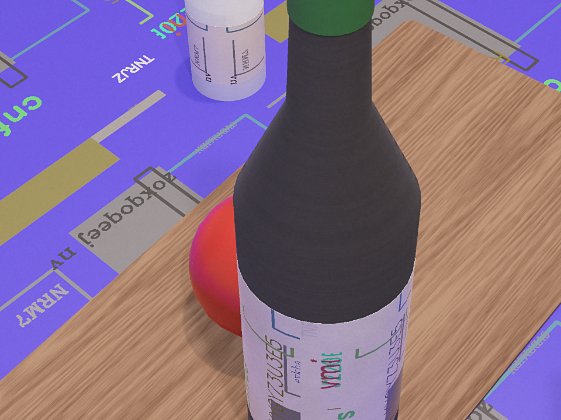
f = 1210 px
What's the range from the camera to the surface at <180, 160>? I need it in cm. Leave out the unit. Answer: 76.3
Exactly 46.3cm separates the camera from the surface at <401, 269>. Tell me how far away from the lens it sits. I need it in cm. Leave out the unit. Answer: 46.3
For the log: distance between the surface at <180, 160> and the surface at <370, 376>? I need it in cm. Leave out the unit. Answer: 25.9
